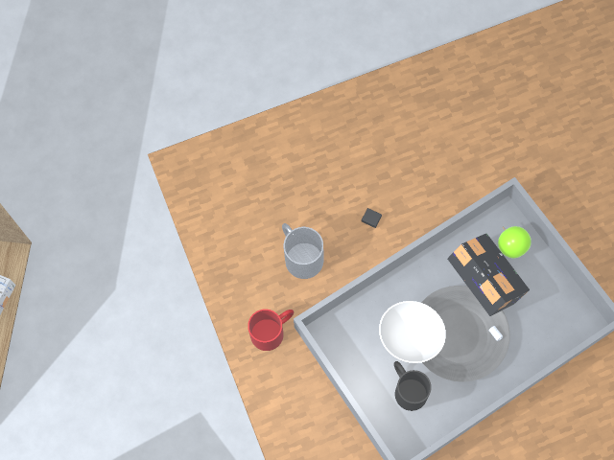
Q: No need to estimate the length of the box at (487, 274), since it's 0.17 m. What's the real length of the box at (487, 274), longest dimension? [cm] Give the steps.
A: Actual size ≈ 17.0 cm (as stated)
Answer: 17.0 cm
